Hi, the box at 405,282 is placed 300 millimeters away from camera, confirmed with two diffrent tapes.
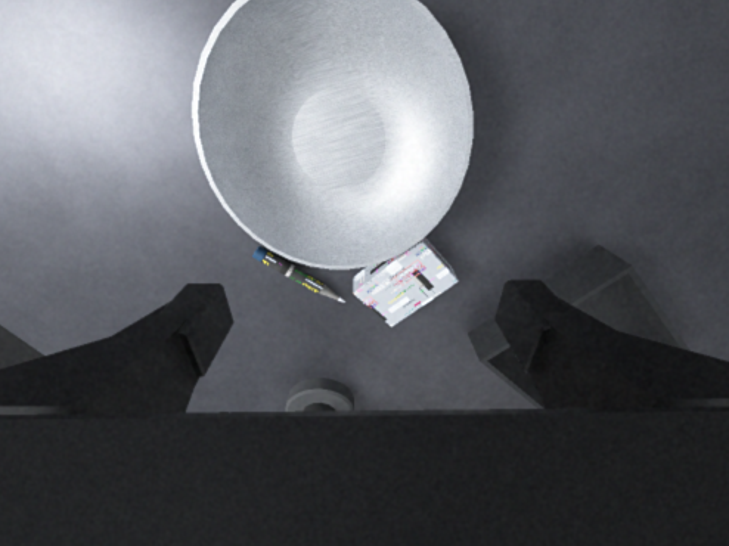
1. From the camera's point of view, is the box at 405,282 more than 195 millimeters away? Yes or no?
yes
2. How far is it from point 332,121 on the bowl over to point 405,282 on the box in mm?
160
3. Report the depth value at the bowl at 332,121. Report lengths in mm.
249
